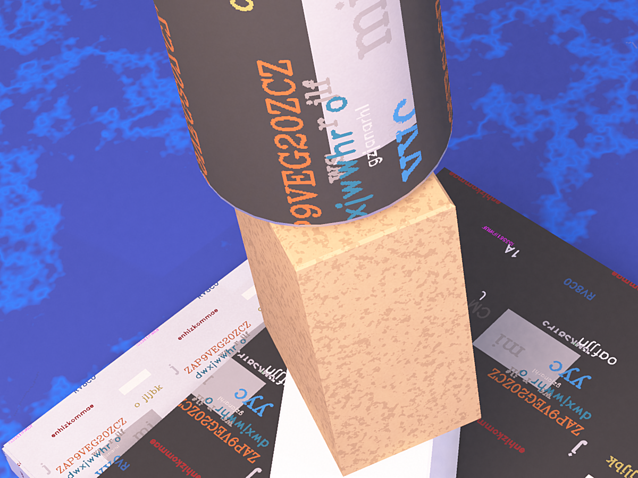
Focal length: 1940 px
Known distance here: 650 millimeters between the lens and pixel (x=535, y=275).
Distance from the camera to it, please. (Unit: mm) 650 millimeters
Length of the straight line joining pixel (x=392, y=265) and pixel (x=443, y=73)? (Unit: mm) 50 millimeters
